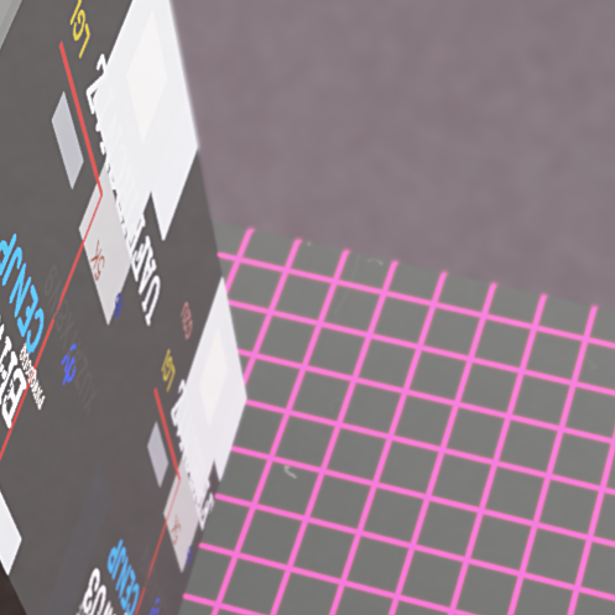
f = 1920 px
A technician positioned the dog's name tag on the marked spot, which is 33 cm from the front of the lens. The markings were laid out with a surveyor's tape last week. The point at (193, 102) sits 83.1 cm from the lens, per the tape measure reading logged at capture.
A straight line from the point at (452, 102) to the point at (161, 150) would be 51.3 cm long.
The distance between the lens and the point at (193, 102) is 83.1 cm.
